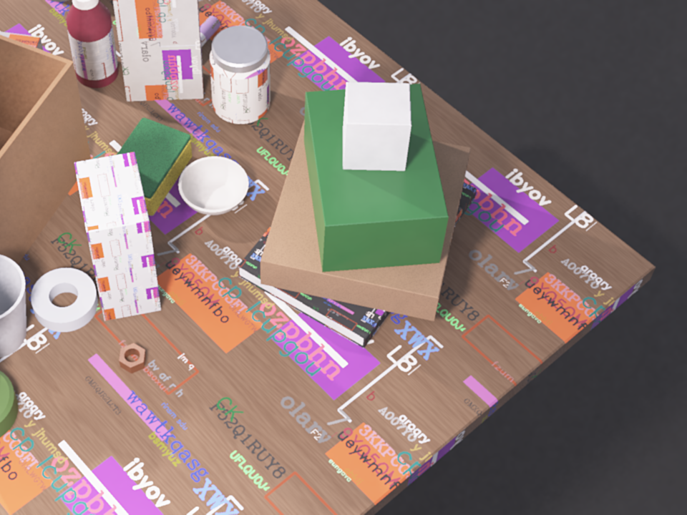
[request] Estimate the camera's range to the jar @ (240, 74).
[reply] around 1.48 m
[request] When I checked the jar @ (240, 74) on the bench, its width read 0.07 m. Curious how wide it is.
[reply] 0.07 m
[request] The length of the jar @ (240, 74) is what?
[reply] around 0.12 m
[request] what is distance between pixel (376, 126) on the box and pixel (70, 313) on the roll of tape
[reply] around 0.4 m
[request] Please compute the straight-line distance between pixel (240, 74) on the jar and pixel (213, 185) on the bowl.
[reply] around 0.14 m
